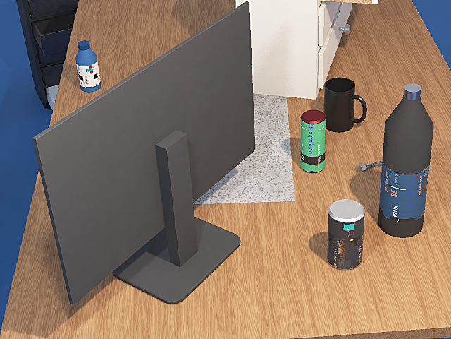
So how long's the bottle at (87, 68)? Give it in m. 0.13 m.
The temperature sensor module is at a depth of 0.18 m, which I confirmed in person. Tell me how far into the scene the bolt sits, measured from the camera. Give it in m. 1.79 m.
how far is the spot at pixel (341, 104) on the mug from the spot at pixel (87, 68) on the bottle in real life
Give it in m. 0.66 m.
